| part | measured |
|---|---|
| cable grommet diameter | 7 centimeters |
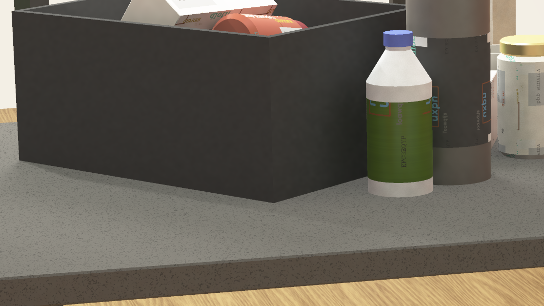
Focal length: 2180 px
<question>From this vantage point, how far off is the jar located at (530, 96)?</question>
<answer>237 centimeters</answer>
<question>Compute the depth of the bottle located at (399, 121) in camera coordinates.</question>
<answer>221 centimeters</answer>
